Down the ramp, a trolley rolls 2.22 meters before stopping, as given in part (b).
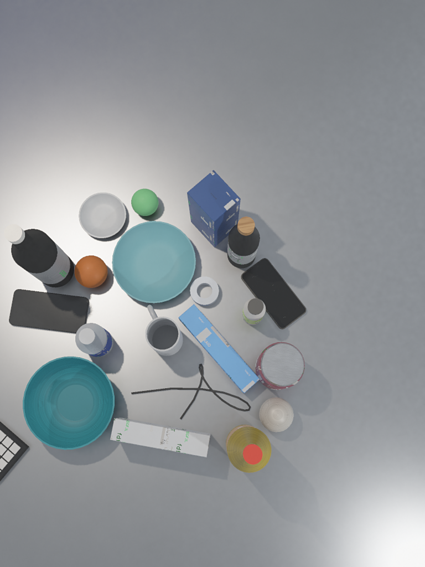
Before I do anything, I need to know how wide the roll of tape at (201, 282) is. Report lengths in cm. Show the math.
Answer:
Depth ≈ 137.2 cm
Edge pixels: (190, 291), (218, 291)
Span in pixels = 218 − 190 = 28 px
Focal length ≈ 670 px
Physical span = depth × span in pixels ÷ focal length = 137.2 × 28 ÷ 670 = 5.7 cm
